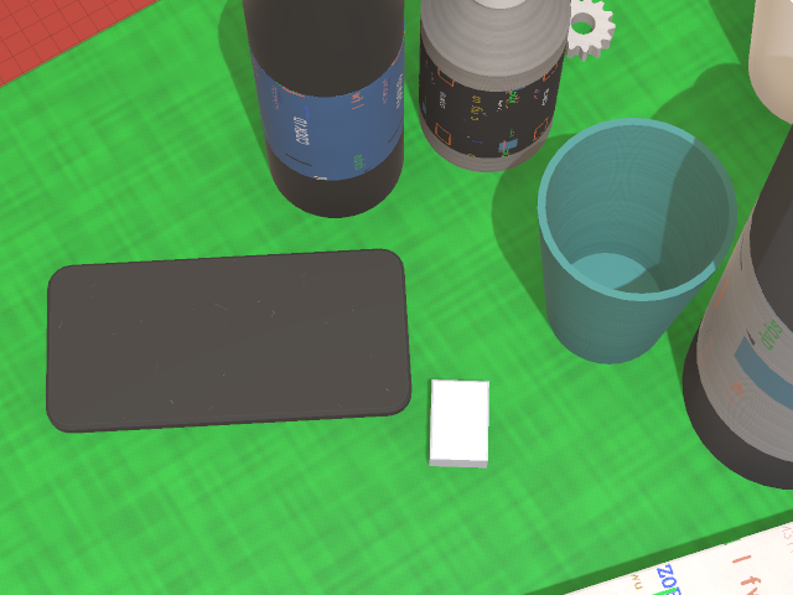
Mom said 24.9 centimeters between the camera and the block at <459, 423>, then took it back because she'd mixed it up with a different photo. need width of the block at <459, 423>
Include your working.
Depth ≈ 72.8 cm
Endpoints: (430, 422), (487, 424)
Size in the image = √((487 − 430)² + (424 − 422)²) = 57 px
Focal length ≈ 1780 px
True size = depth × size in the image / focal length = 72.8 × 57 / 1780 = 2.3 cm
